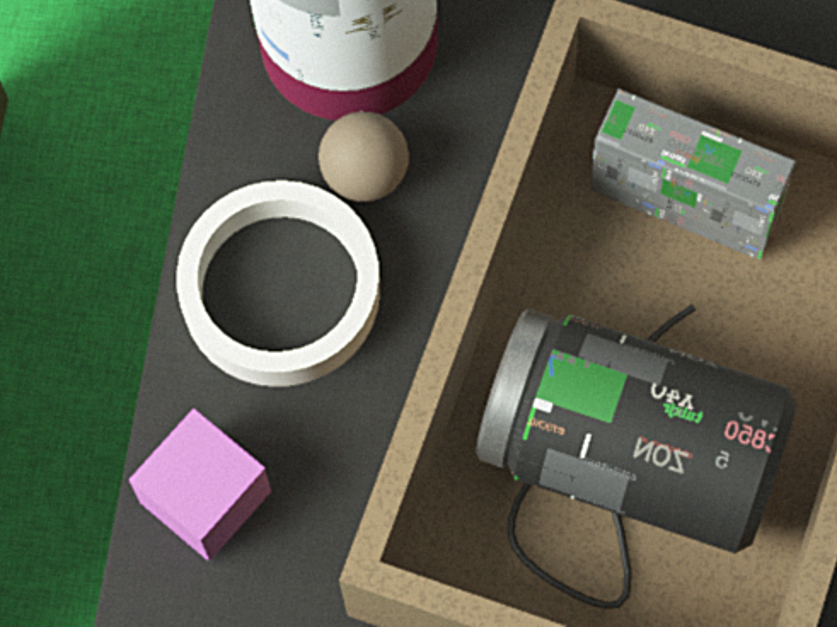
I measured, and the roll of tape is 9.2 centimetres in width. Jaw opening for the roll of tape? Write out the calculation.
Real span ≈ 9.2 cm (from the question)
No estimate is needed, so the answer is 9.2 cm.
